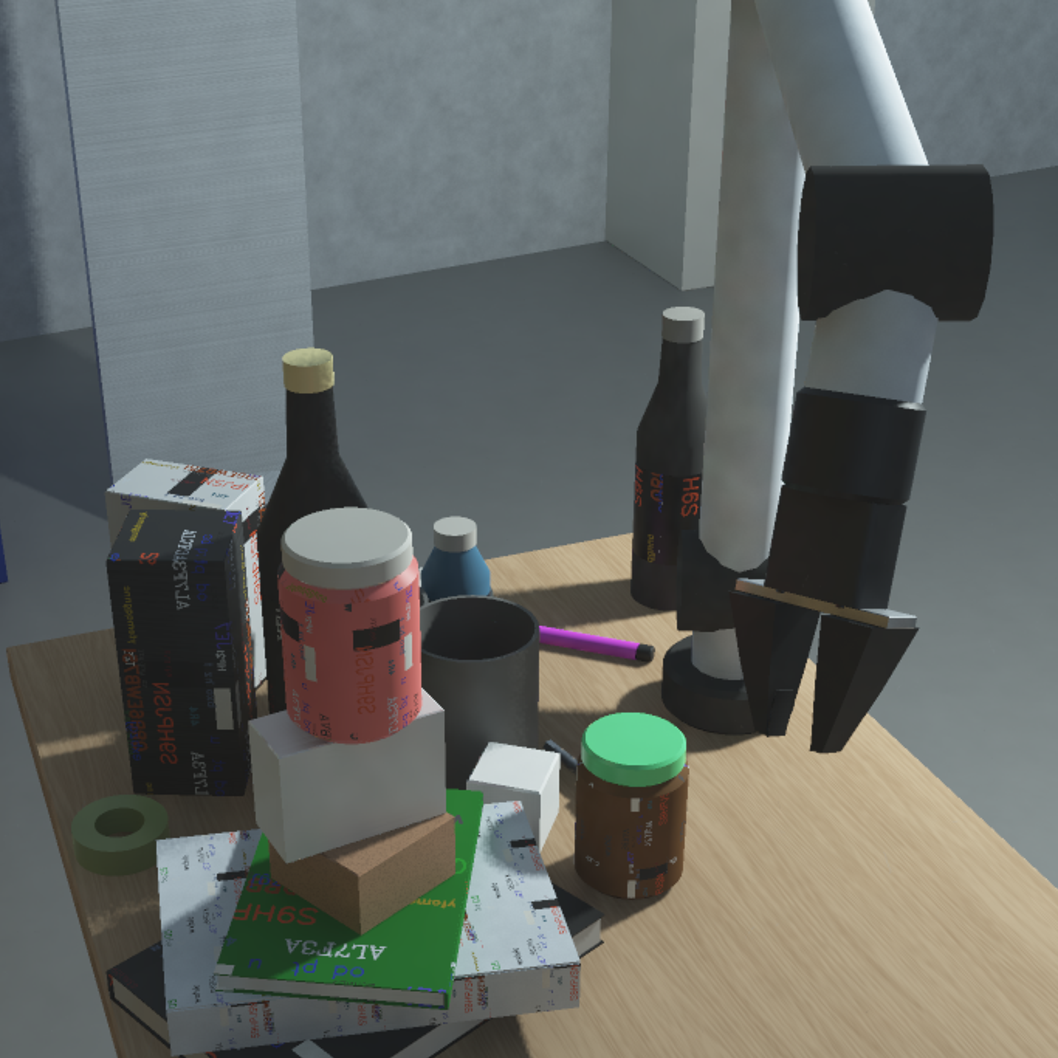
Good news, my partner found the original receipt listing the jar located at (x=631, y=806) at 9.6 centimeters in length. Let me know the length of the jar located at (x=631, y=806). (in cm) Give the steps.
True span ≈ 9.6 cm (as stated)
So the length is 9.6 cm.
